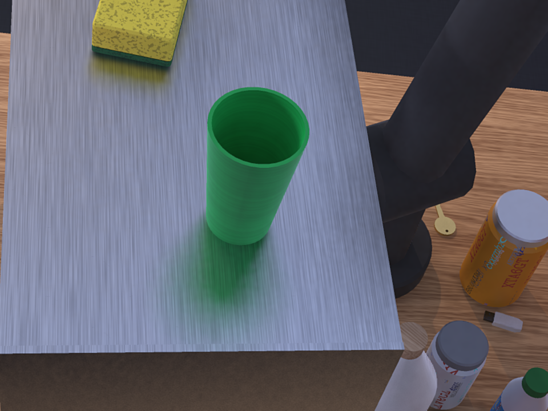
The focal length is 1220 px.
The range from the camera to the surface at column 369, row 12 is 272 centimetres.
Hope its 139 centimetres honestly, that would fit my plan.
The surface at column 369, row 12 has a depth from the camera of 272 centimetres.
